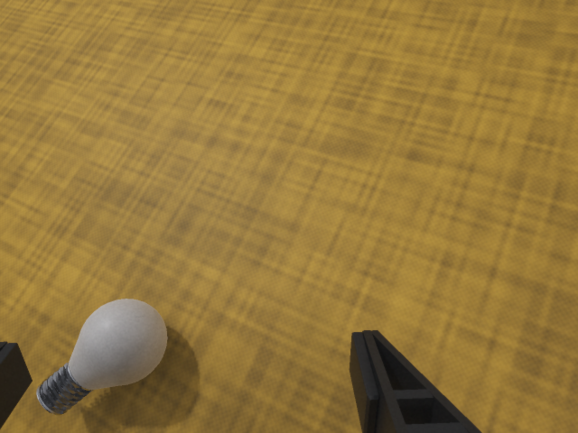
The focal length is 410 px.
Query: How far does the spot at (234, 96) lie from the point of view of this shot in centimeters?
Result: Approximately 17.6cm
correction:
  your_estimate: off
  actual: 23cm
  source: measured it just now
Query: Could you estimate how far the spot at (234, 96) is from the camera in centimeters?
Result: 23cm
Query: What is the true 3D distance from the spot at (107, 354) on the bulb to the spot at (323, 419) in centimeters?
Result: Approximately 8.3cm
